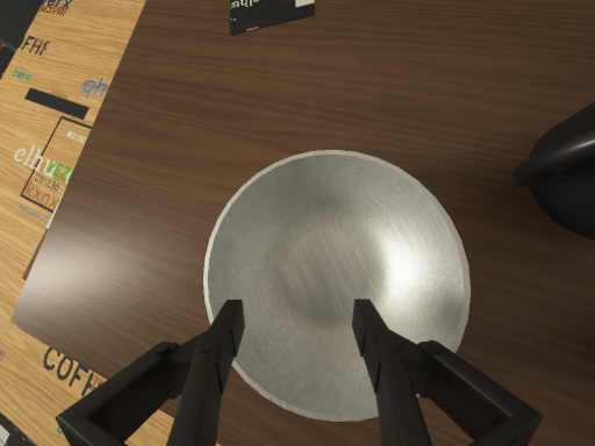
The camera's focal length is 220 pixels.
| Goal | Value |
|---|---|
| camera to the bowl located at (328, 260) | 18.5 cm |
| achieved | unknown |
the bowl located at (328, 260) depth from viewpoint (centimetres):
16.6
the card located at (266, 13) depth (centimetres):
21.8
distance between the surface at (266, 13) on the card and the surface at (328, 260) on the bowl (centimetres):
24.6
